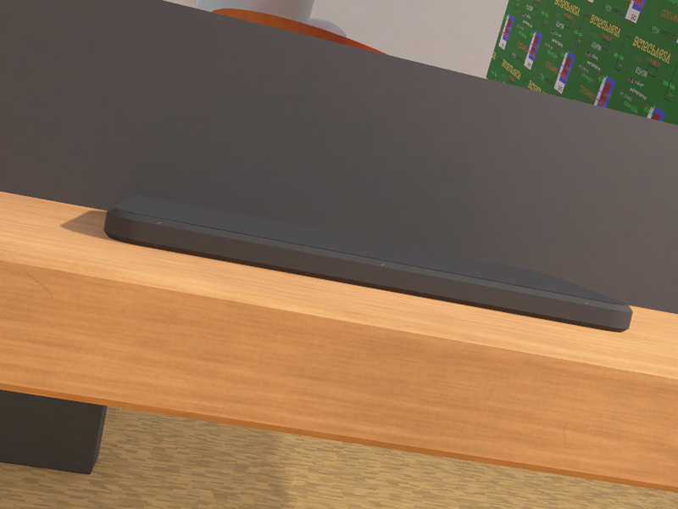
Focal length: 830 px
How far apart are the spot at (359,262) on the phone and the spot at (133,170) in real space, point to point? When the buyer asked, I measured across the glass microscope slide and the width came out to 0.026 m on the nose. approx. 0.107 m
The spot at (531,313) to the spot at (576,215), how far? approx. 0.109 m
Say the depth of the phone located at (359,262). approx. 0.226 m
